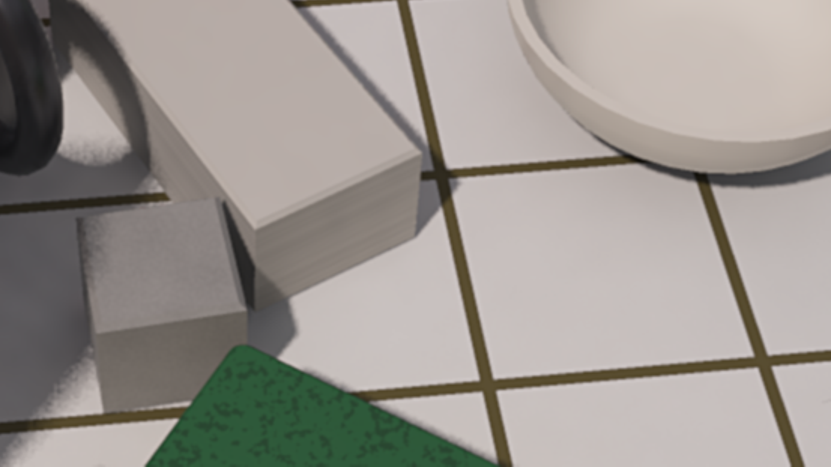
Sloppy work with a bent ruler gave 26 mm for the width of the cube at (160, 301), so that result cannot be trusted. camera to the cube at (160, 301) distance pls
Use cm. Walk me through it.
Actual size ≈ 3.1 cm
Edges: (86, 316), (240, 291)
Apparent size = √((240 − 86)² + (316 − 291)²) = 156 px
Focal length ≈ 2090 px
Distance = focal length × actual size ÷ apparent size = 2090 × 3.1 ÷ 156 = 41.5 cm
